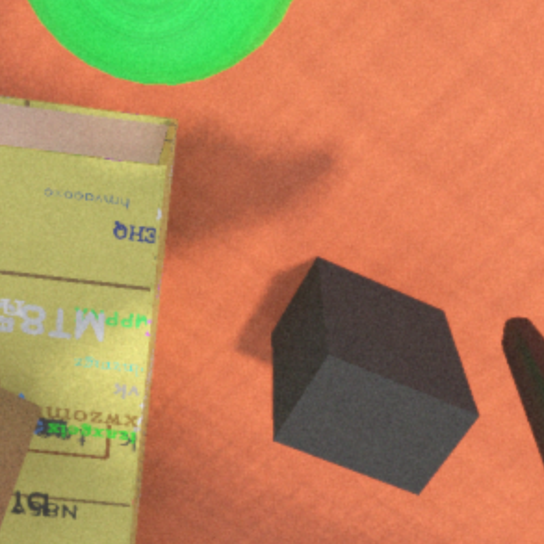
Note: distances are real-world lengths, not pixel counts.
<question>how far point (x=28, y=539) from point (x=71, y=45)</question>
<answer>around 0.176 metres</answer>
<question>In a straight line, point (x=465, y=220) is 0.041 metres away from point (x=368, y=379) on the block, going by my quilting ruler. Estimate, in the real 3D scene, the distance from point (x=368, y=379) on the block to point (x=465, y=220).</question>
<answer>0.041 metres</answer>
